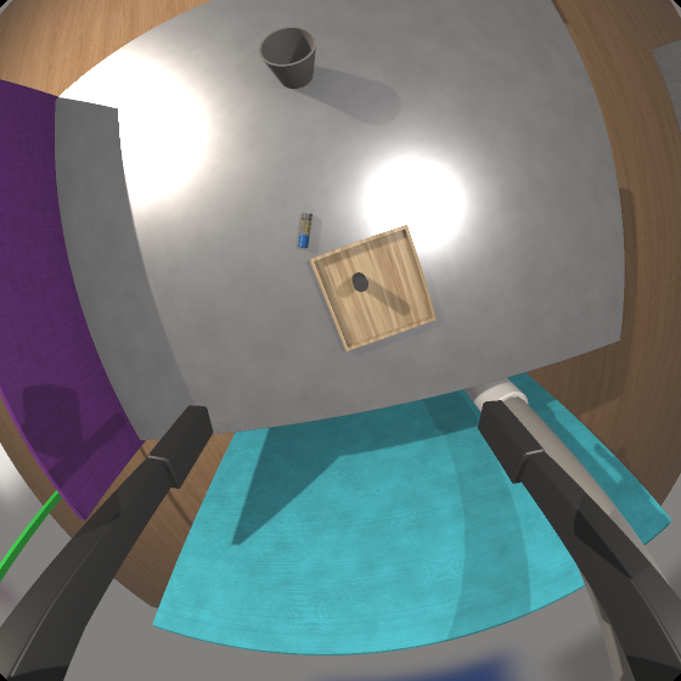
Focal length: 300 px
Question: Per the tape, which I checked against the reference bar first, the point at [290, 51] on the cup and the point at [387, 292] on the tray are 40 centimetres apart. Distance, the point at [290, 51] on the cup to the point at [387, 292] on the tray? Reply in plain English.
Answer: The answer is 40 centimetres.

